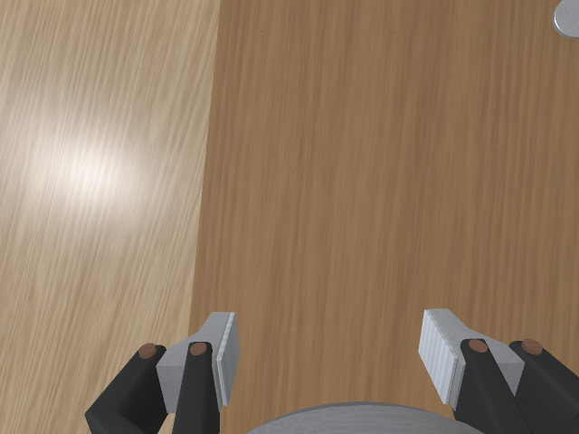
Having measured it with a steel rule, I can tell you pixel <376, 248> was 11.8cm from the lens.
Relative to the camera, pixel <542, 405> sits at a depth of 6.2cm.
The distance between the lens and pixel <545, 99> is 11.1cm.
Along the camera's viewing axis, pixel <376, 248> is 11.8cm out.
